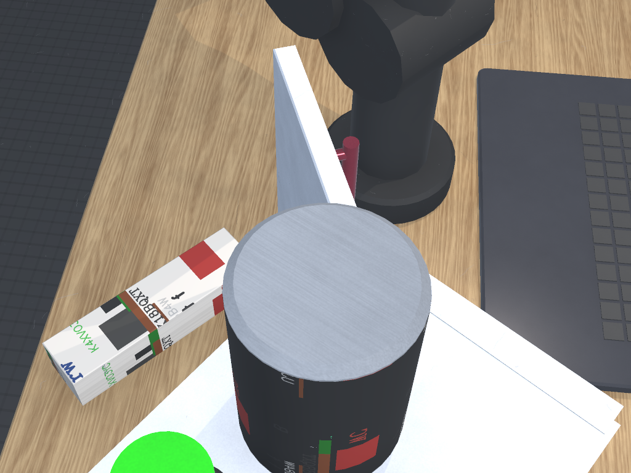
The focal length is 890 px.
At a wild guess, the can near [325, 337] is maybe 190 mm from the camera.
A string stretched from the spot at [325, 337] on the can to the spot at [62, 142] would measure 1511 mm.
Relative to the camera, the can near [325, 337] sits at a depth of 299 mm.
